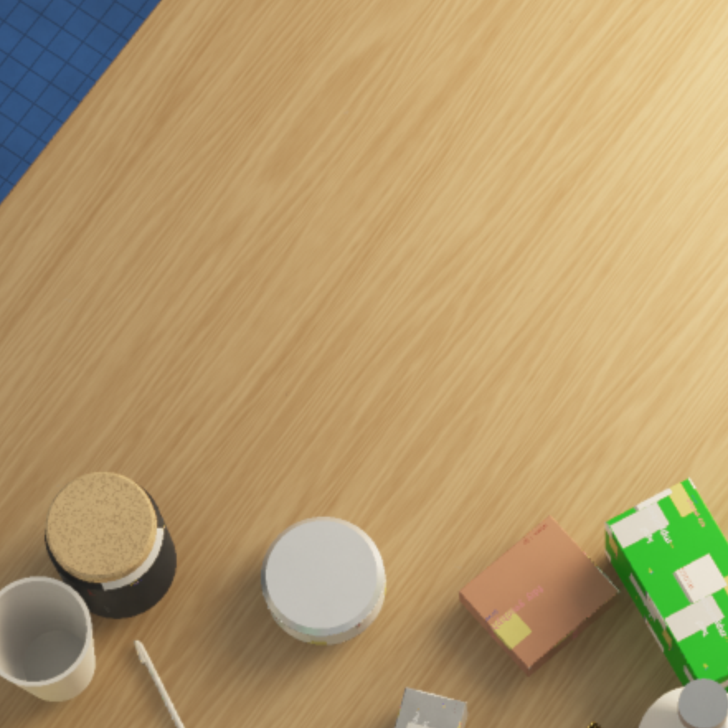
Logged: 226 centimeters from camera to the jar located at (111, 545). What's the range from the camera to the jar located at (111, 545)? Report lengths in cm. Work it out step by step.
Distance from the camera ~ 226.0 cm, as given
No estimate is needed, so the answer is 226.0 cm.
